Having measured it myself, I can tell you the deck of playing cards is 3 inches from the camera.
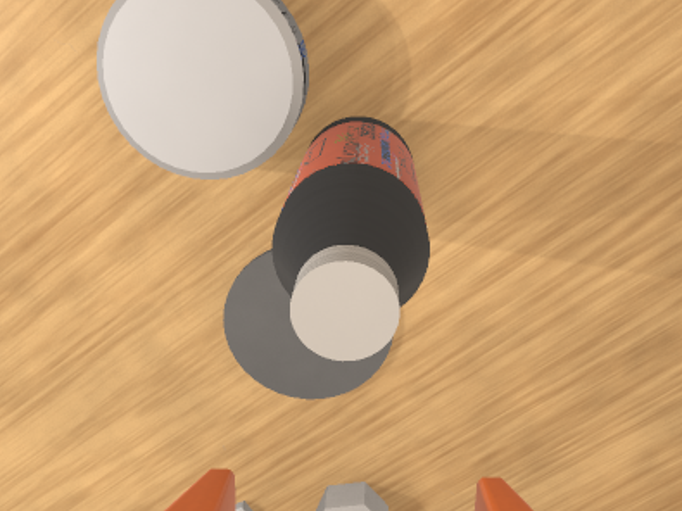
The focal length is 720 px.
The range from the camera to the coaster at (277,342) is 15 inches.
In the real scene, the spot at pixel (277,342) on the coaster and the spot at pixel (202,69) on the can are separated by 6 inches, point to point.
